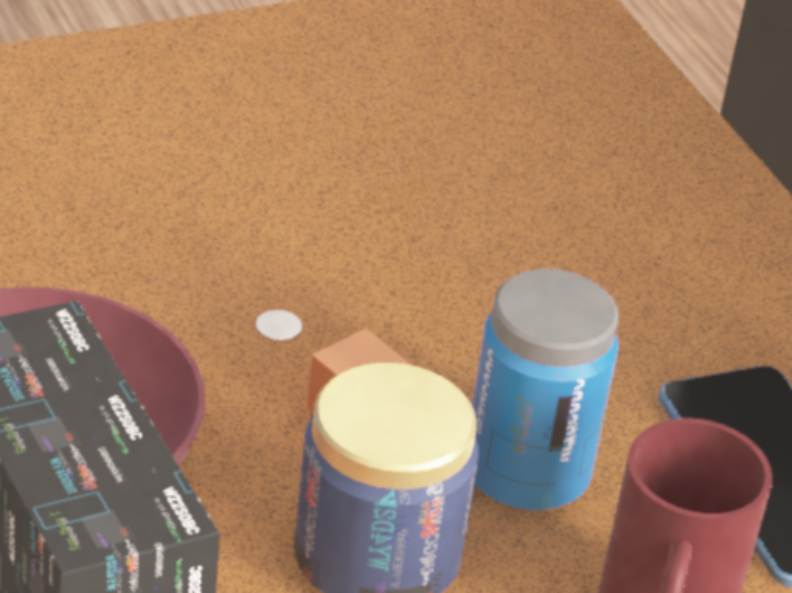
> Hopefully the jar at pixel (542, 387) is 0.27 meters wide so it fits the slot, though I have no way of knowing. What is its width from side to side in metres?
0.06 meters
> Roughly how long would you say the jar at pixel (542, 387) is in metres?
0.12 meters
